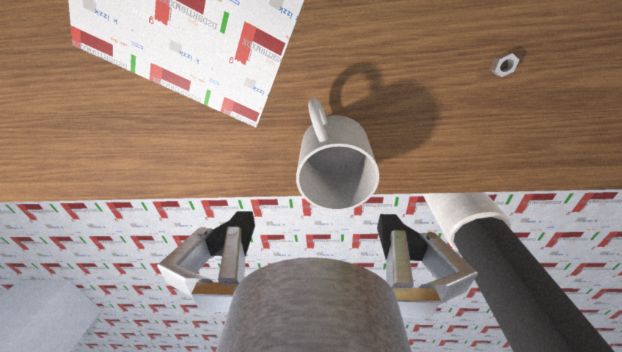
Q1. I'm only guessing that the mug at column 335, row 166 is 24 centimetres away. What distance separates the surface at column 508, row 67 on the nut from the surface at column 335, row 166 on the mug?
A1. 21.4 centimetres.

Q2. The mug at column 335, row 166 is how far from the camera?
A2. 32.7 centimetres.

